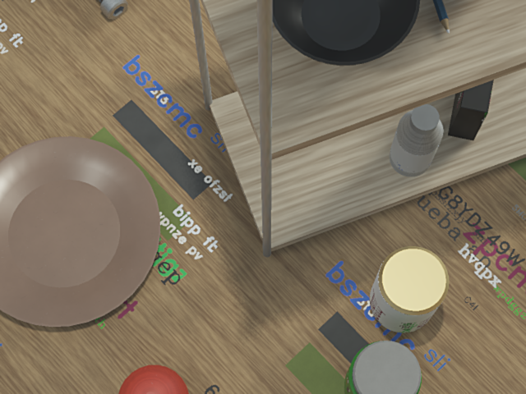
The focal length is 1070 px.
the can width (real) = 2.8 inches.
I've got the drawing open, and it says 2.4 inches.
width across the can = 2.4 inches.
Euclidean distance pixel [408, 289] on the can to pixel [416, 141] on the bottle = 5.5 inches.
